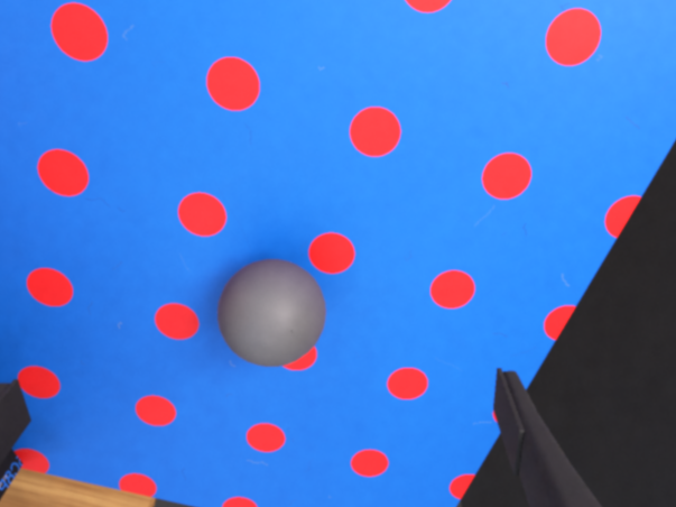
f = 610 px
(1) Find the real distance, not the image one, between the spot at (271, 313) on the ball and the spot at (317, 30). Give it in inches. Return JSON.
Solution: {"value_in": 3.7}
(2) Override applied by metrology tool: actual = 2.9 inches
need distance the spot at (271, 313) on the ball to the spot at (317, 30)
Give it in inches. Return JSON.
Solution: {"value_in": 2.9}
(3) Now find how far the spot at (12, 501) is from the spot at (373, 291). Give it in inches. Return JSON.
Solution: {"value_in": 6.7}
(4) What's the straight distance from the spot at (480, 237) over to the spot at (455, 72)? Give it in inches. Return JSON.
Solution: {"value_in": 1.9}
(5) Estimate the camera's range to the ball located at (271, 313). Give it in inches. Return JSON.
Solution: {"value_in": 6.4}
